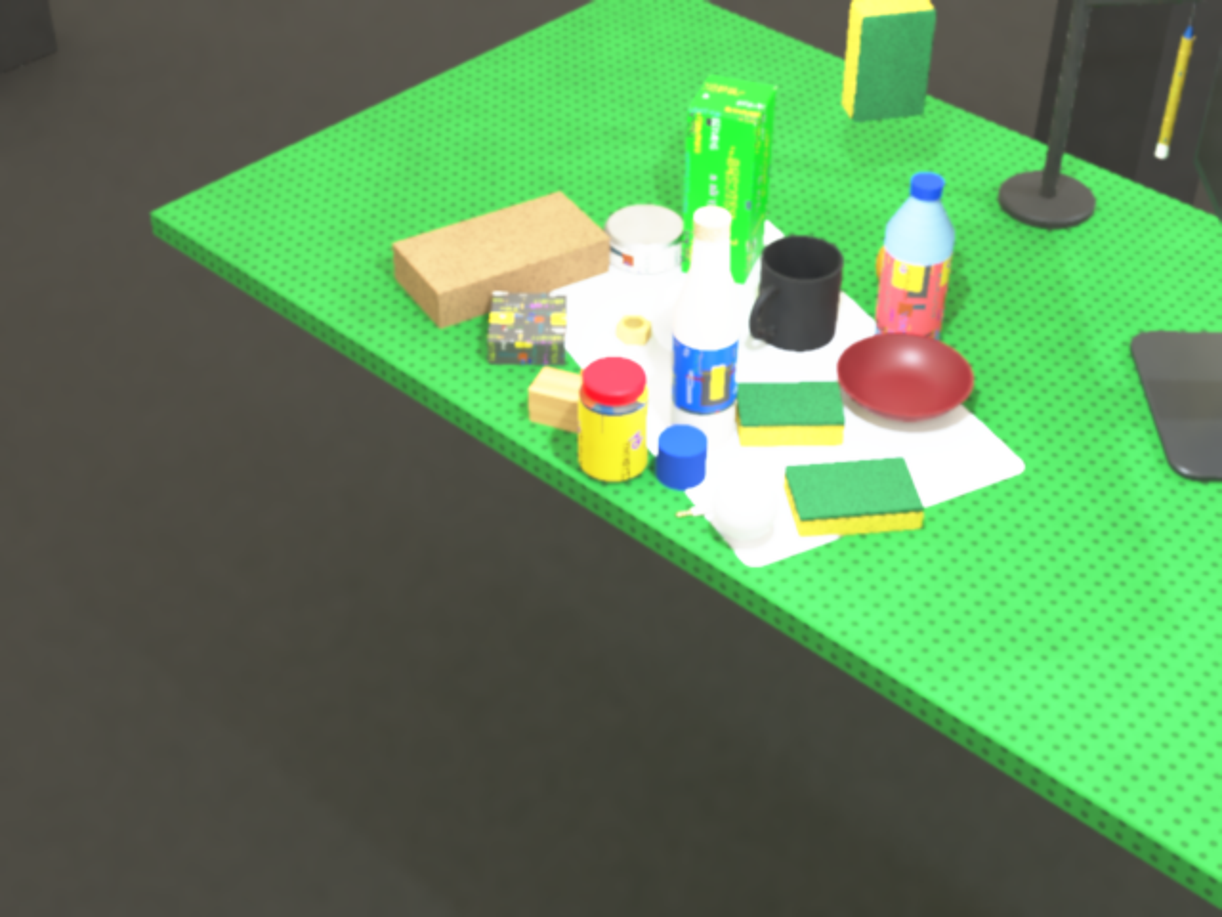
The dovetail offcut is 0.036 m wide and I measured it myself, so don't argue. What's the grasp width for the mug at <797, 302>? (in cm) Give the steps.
Depth ≈ 179.3 cm
Opposite edges: (759, 287), (838, 300)
Size in pixels = √((838 − 759)² + (300 − 287)²) = 80 px
Focal length ≈ 1890 px
Real size = depth × size in pixels ÷ focal length = 179.3 × 80 ÷ 1890 = 7.6 cm
